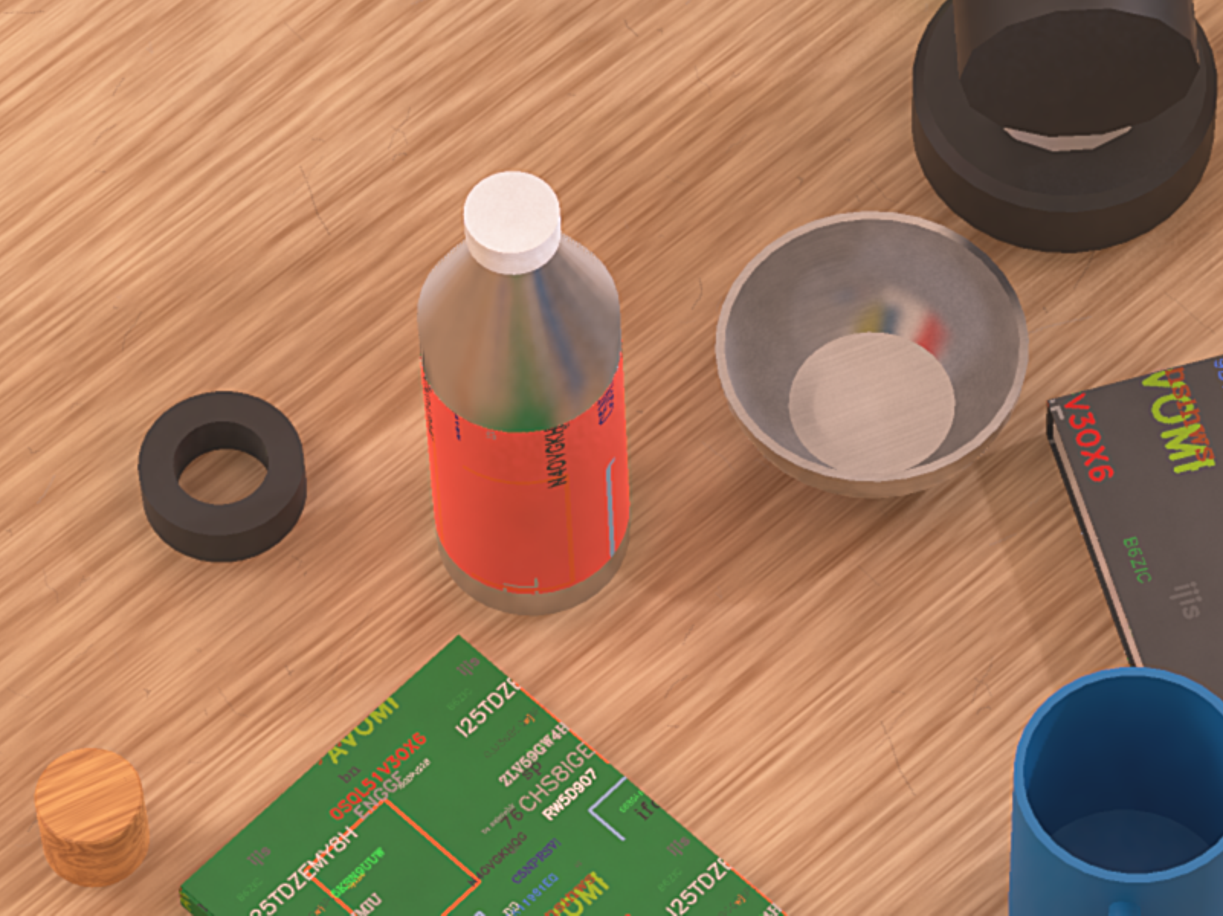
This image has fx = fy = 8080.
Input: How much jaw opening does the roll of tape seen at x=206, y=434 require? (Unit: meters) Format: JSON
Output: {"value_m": 0.06}
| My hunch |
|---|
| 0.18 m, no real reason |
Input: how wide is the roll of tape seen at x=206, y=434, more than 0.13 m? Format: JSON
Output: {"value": false}
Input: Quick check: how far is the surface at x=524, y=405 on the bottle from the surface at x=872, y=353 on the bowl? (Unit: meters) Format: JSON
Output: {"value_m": 0.2}
